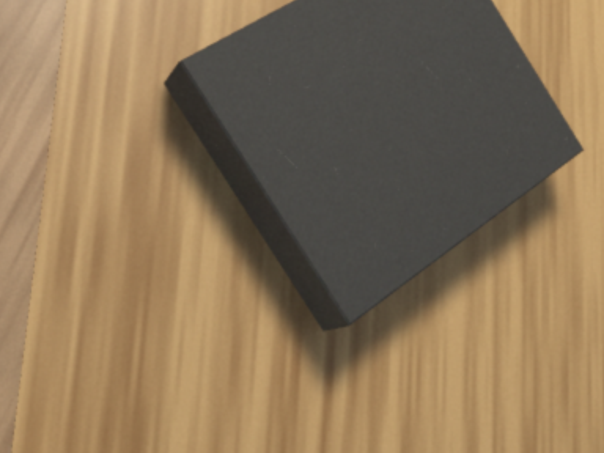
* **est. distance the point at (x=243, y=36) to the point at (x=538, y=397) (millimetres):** 178
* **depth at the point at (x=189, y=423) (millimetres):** 318
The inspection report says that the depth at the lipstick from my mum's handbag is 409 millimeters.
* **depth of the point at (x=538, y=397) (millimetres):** 368
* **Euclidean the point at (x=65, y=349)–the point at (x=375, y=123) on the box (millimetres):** 129
